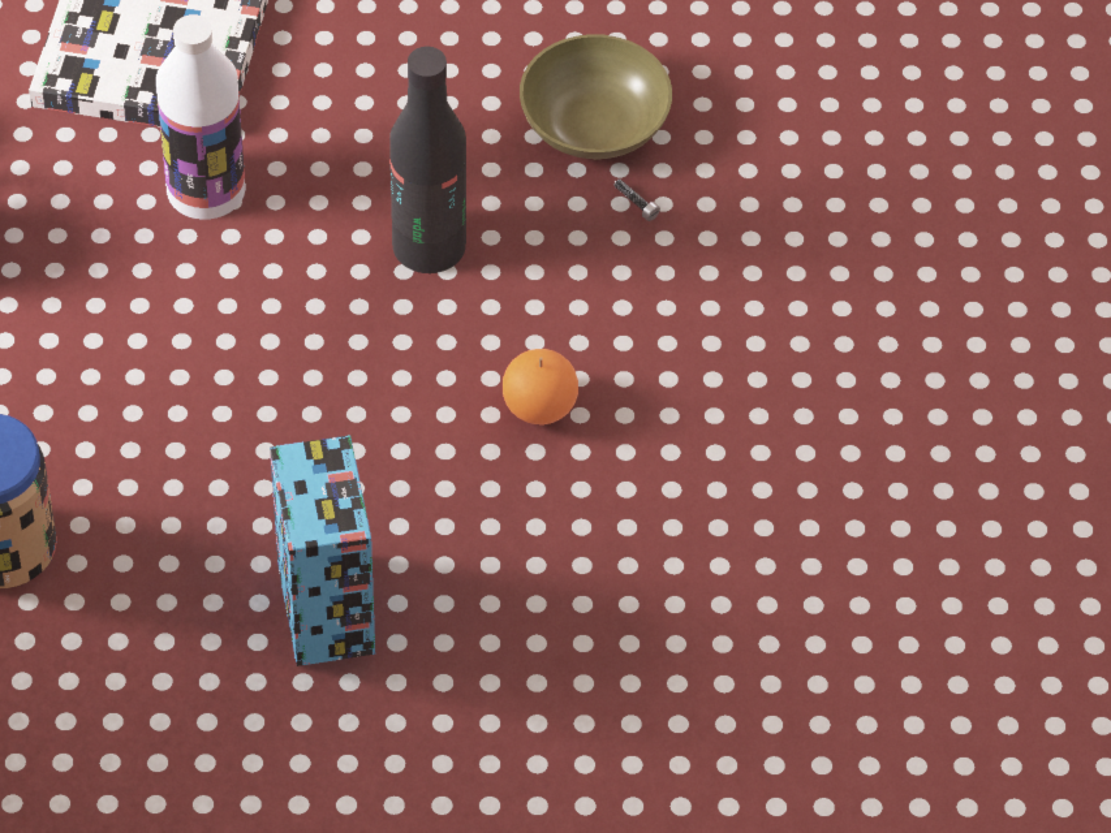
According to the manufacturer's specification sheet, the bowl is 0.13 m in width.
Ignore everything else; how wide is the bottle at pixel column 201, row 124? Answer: around 0.07 m
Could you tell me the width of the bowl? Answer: 0.13 m
